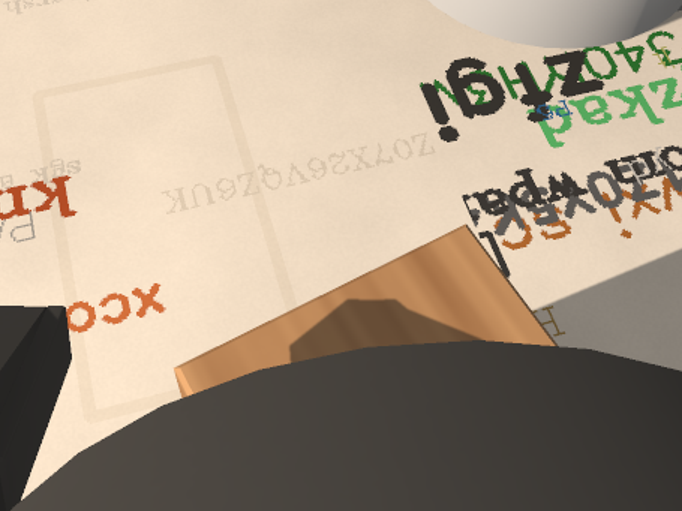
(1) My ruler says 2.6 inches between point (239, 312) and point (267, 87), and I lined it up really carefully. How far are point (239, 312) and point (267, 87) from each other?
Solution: 2.6 inches
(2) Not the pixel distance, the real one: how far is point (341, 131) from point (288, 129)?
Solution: Roughly 0.5 inches
